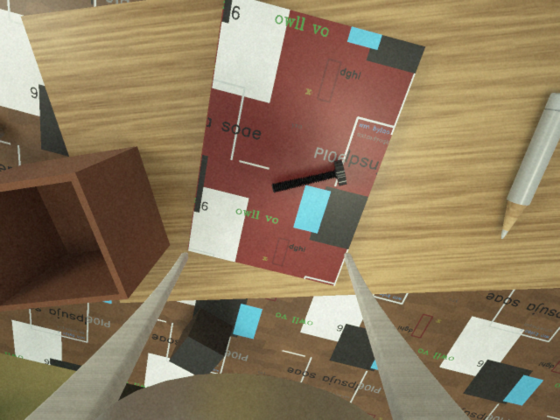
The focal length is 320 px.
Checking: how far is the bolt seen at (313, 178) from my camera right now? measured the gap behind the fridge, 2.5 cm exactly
24.2 cm

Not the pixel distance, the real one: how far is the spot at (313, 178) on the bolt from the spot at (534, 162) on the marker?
16.2 cm

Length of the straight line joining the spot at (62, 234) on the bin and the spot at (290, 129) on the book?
23.5 cm

